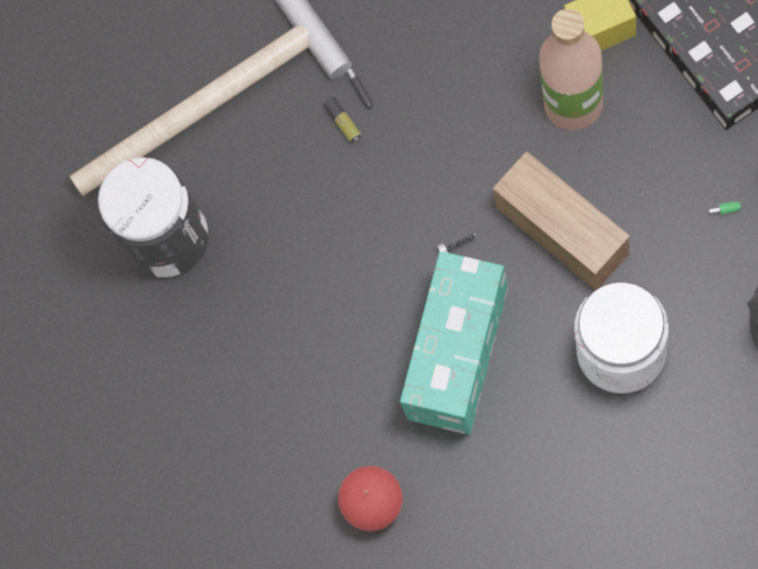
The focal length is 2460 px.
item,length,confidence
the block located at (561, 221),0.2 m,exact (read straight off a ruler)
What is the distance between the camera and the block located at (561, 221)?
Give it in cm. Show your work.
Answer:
Physical size = 20.0 cm (as stated)
Edges: (506, 174), (617, 267)
Size in the image = √((617 - 506)² + (267 - 174)²) = 145 px
Distance = focal length · physical size / size in the image = 2460 · 20.0 / 145 = 339.3 cm
